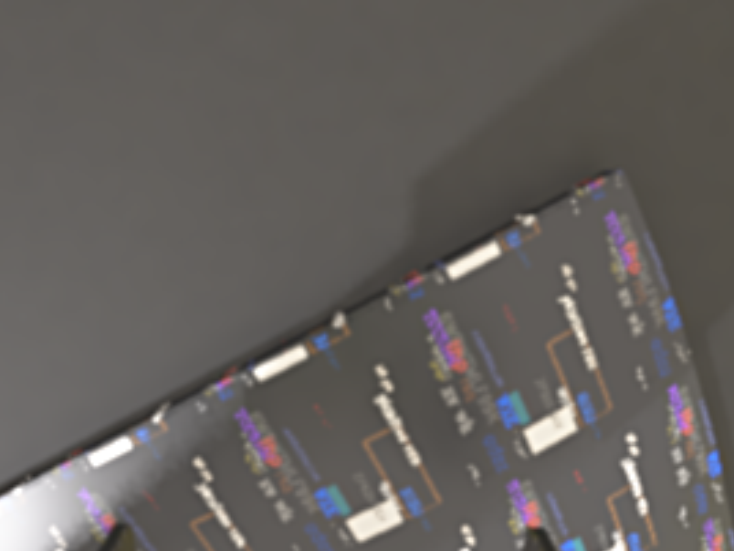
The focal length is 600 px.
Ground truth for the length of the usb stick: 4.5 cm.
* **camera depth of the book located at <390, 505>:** 14.9 cm
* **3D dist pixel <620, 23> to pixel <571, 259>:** 6.8 cm
